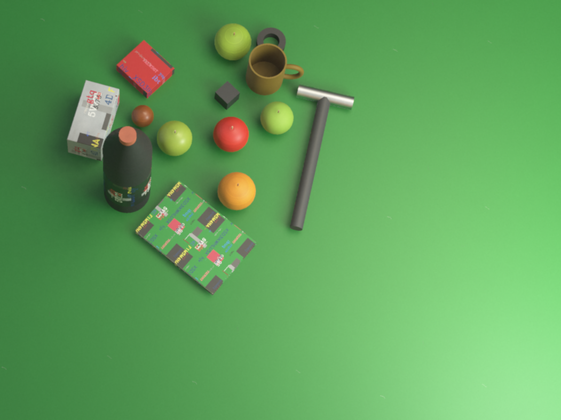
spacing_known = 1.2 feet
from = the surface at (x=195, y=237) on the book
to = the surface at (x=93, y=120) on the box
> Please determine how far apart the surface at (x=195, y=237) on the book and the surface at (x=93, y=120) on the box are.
Based on your figure, 1.2 feet.
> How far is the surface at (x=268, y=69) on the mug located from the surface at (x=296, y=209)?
I get 1.2 feet.
